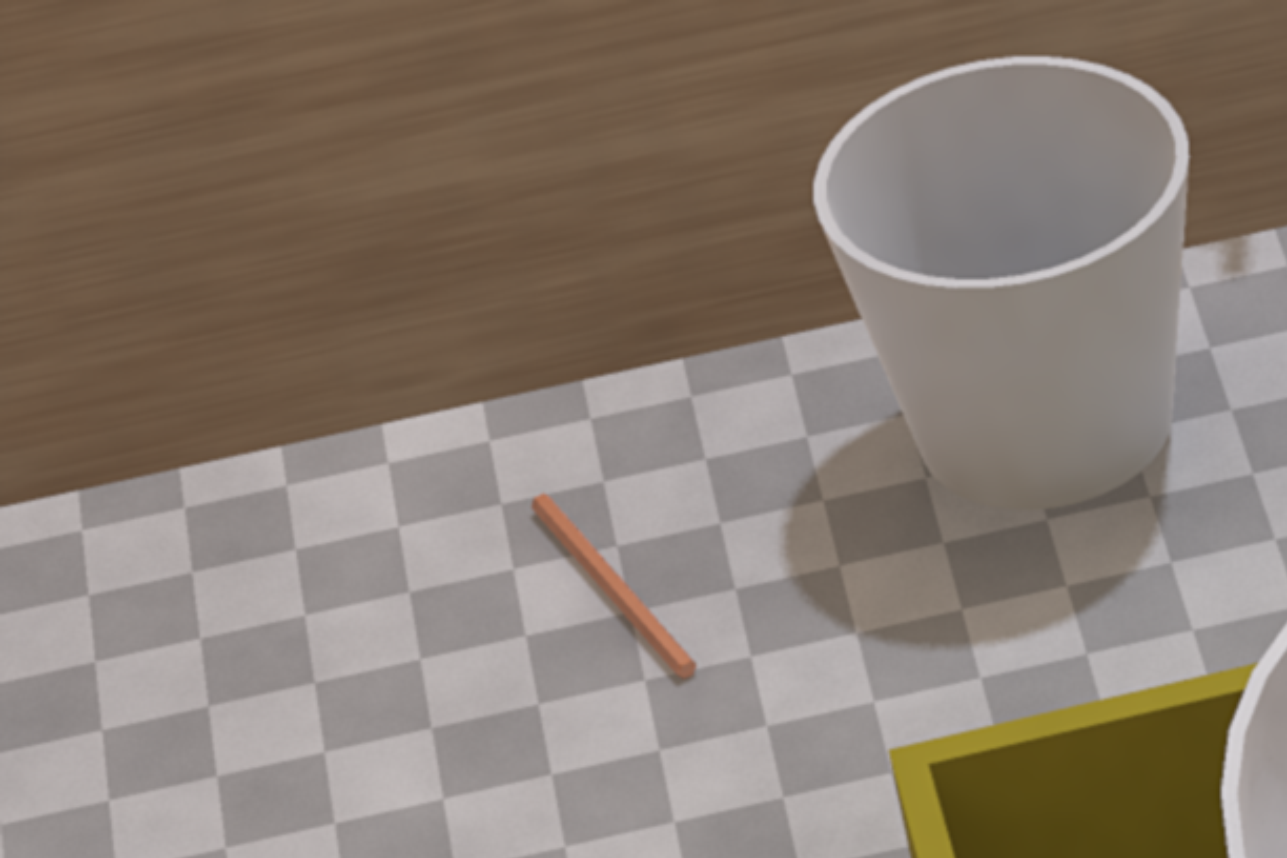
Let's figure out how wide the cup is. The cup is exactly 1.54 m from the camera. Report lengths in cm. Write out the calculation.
Distance from the camera ~ 154.0 cm (your figure)
Edges: (848, 282), (1180, 282)
Span in pixels = 1180 - 848 = 332 px
Focal length ~ 5810 px
Physical span = distance from the camera * span in pixels / focal length = 154.0 * 332 / 5810 = 8.8 cm
